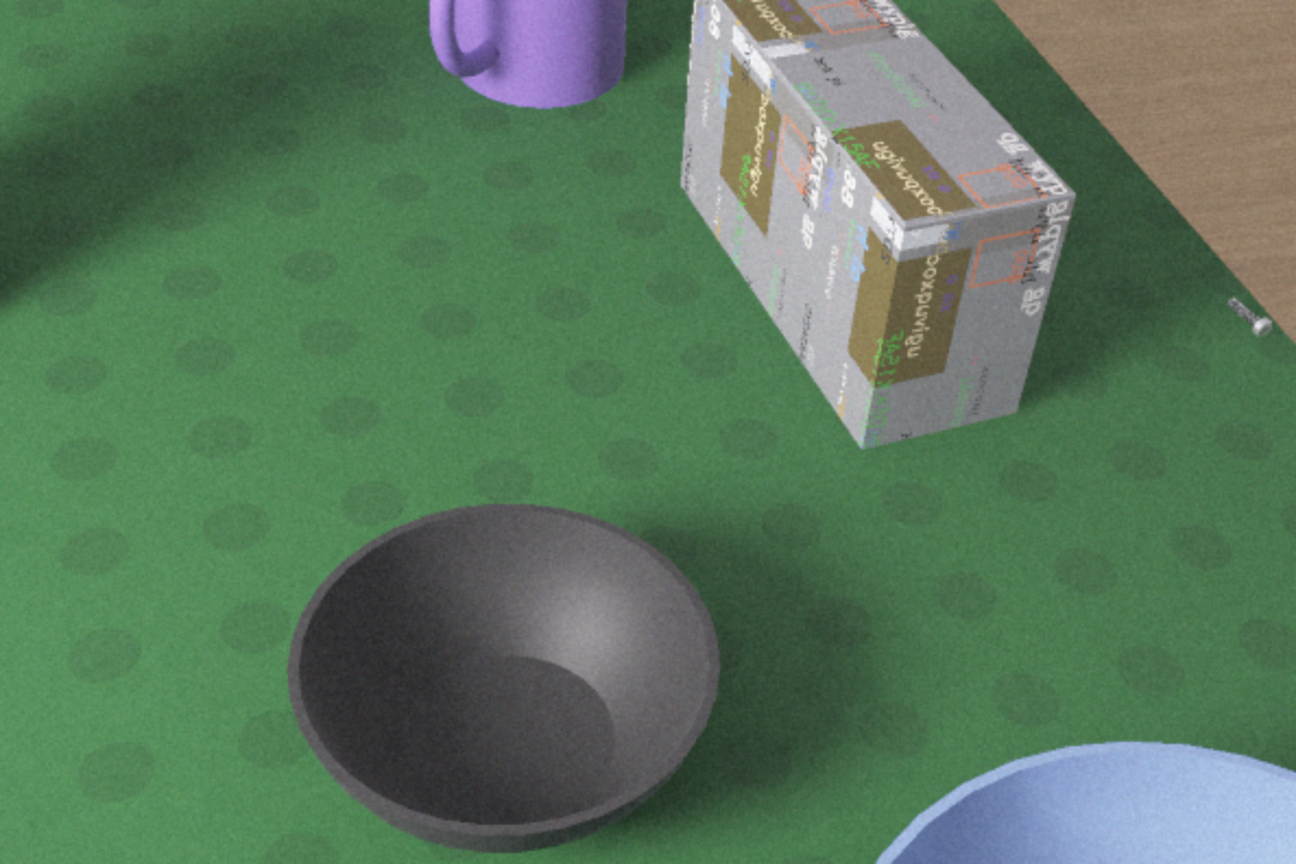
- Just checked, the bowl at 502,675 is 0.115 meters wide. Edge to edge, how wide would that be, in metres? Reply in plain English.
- From what you told me, 0.115 meters.
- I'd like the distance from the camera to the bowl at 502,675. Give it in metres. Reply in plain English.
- 0.496 meters.
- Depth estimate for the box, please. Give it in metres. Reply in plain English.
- Depth: 0.534 meters.
